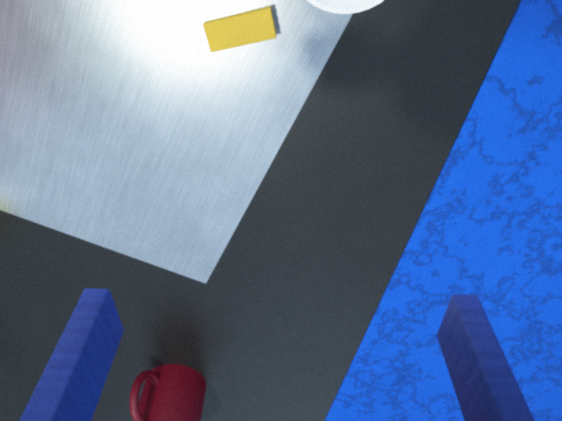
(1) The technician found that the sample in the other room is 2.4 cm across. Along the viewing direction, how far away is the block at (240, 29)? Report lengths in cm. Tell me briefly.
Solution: Maybe 32.6 cm.
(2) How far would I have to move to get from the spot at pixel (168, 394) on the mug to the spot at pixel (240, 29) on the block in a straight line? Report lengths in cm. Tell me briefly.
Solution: approx 42.8 cm
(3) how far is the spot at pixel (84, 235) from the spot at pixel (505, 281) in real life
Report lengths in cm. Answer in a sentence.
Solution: I'd say 141.3 cm.
